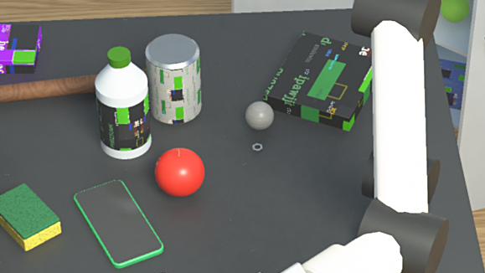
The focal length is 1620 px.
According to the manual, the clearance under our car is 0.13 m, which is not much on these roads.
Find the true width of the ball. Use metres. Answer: 0.04 m
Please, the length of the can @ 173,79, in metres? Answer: 0.12 m
